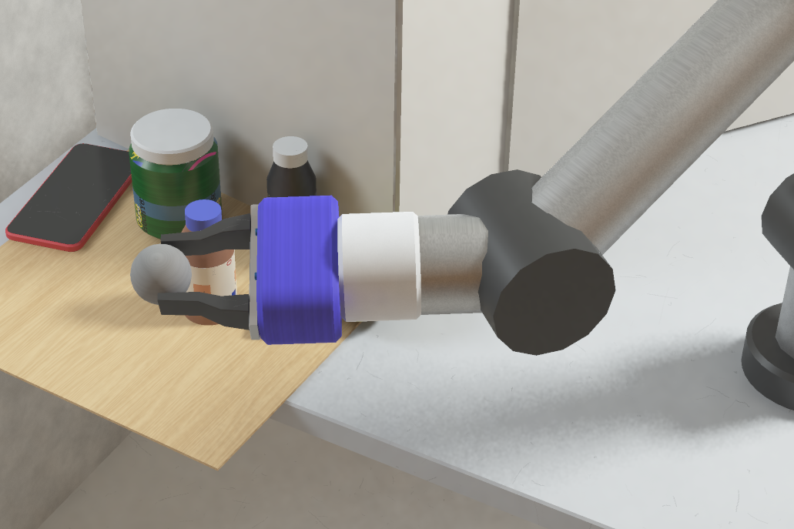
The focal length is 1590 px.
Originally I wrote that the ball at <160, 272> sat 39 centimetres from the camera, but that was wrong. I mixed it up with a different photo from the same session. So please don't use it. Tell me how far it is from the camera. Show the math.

True span ≈ 3.9 cm
Edge pixels: (132, 285), (187, 259)
Span in the image = √((187 − 132)² + (285 − 259)²) = 61 px
Depth = focal length × true span ÷ span in the image = 1590 × 3.9 ÷ 61 = 101.7 cm
